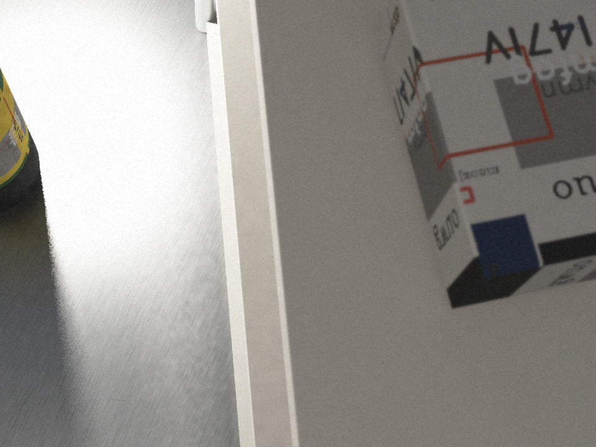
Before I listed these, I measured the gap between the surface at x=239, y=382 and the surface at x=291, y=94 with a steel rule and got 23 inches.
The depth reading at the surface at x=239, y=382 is 34.3 inches.
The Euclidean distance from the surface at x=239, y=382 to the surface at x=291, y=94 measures 23 inches.
